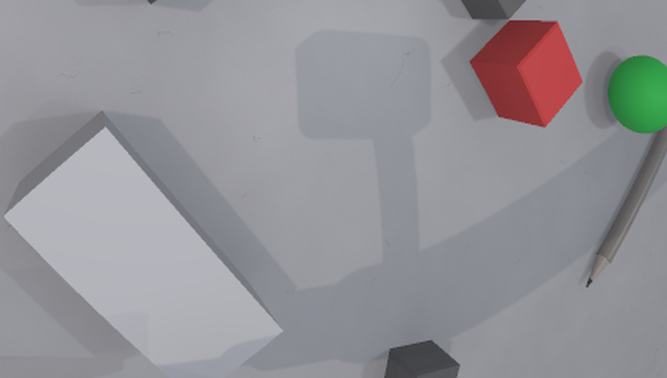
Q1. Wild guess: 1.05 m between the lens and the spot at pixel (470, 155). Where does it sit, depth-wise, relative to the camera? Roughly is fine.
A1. 0.23 m

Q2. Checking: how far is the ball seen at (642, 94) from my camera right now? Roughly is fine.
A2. 0.23 m

